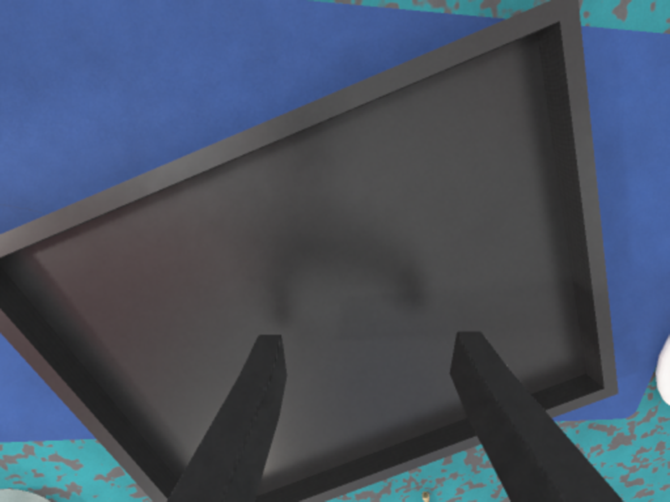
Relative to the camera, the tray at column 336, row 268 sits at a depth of 0.149 m.
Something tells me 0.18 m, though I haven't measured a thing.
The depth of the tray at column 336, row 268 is 0.149 m.
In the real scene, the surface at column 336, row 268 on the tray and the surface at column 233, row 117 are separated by 0.078 m, point to point.
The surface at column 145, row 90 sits 0.122 m from the camera.
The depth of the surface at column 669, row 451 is 0.218 m.
